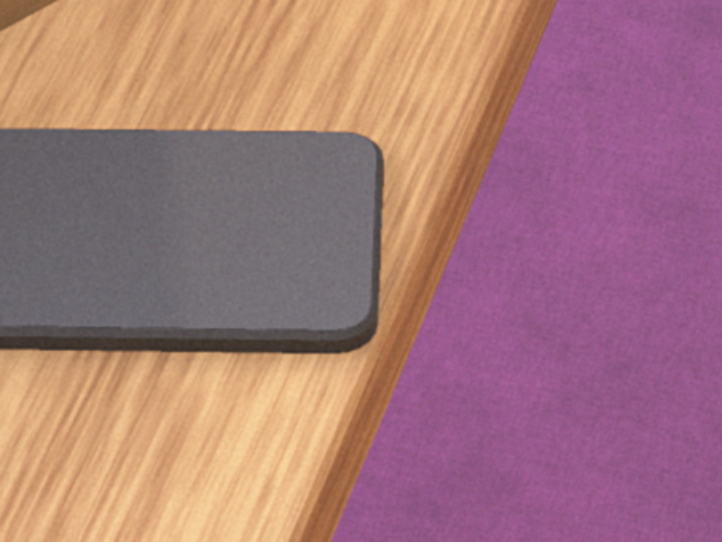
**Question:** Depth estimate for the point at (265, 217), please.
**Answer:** Measured from the camera, the point at (265, 217) is 0.897 m away.

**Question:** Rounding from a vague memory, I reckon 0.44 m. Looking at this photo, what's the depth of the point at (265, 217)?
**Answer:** The point at (265, 217) sits 0.897 m from the camera.

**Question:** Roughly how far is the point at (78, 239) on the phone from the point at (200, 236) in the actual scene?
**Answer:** The Euclidean distance from the point at (78, 239) on the phone to the point at (200, 236) measures 0.031 m.

